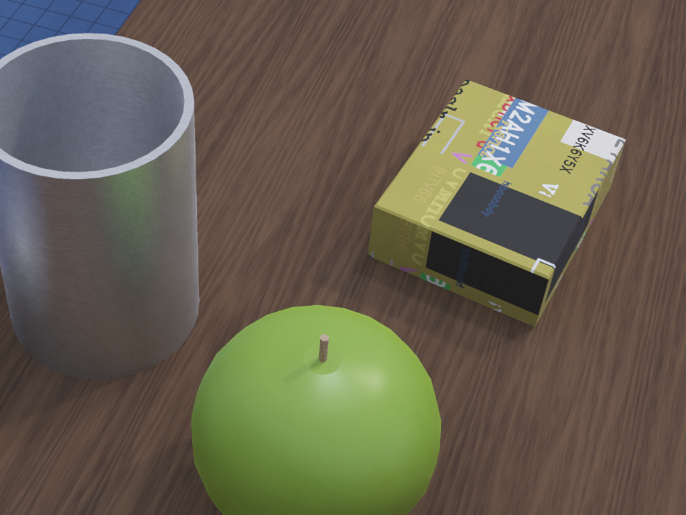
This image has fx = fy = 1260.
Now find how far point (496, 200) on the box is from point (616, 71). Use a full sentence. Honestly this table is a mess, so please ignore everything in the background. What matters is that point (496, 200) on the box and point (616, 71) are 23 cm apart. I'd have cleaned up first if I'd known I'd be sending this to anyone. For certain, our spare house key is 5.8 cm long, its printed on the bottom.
Between point (496, 200) on the box and point (616, 71), the distance is 23 cm.

